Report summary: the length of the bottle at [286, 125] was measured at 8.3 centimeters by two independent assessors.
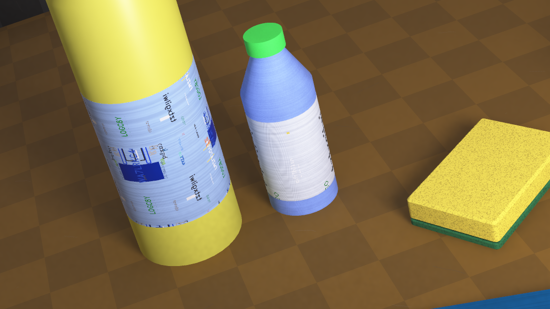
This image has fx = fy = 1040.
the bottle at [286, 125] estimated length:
8.3 centimeters.
